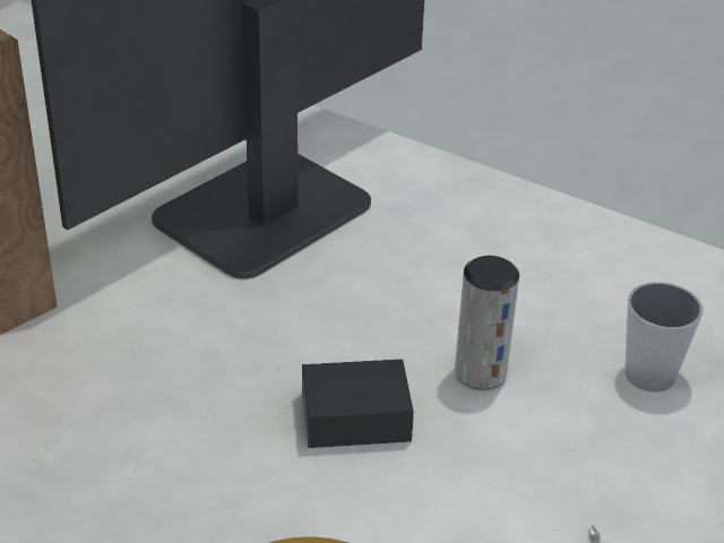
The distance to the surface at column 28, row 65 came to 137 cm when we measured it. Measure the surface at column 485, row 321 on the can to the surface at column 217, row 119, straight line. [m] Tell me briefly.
I get 0.28 m.
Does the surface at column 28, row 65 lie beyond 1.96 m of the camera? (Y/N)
N
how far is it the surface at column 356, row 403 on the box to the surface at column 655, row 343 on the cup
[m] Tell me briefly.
0.22 m
